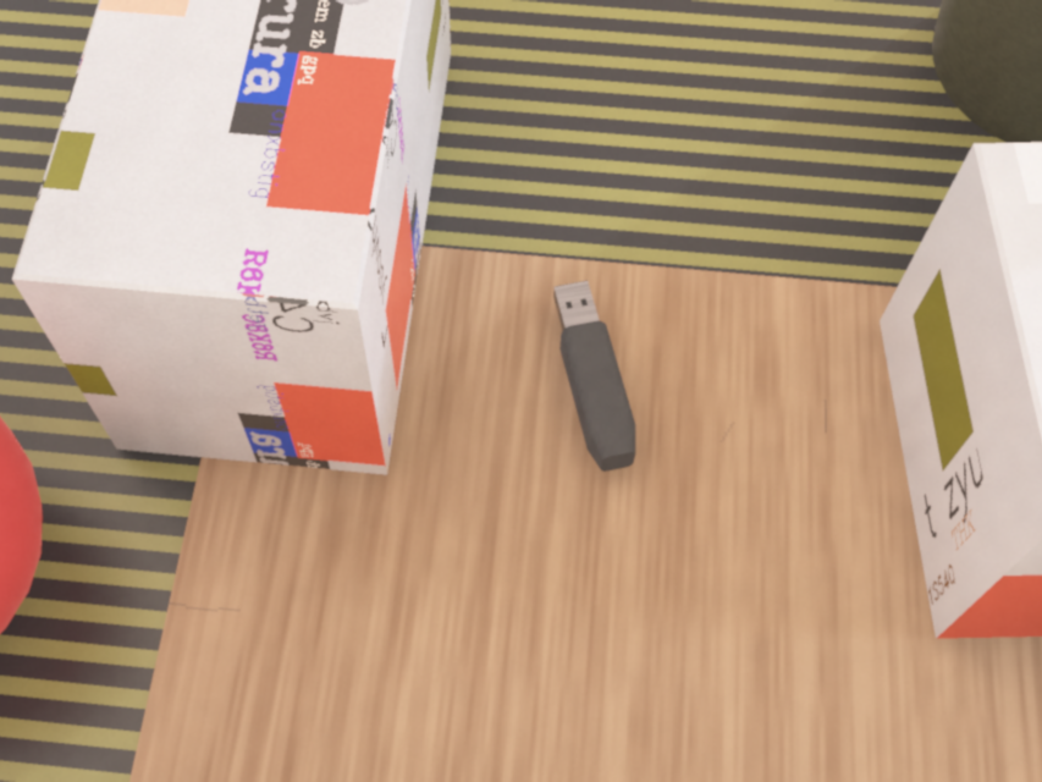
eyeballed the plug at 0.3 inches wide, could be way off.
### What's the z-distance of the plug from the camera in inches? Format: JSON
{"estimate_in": 11.4}

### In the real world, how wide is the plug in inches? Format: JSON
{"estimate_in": 0.4}

